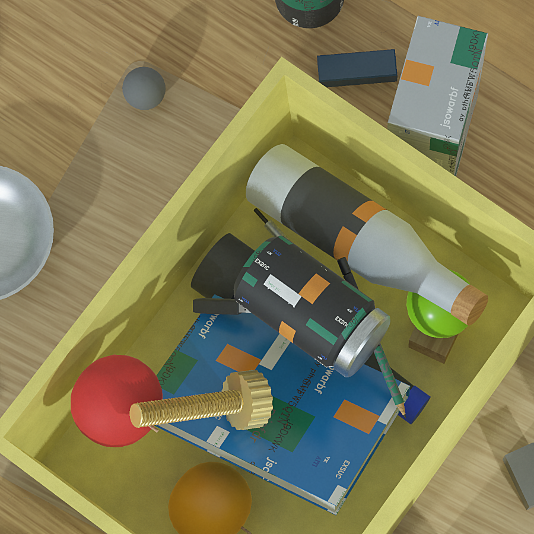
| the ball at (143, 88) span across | 0.04m |
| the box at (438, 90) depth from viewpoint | 1.49m |
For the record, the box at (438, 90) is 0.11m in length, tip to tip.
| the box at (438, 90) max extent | 0.11m |
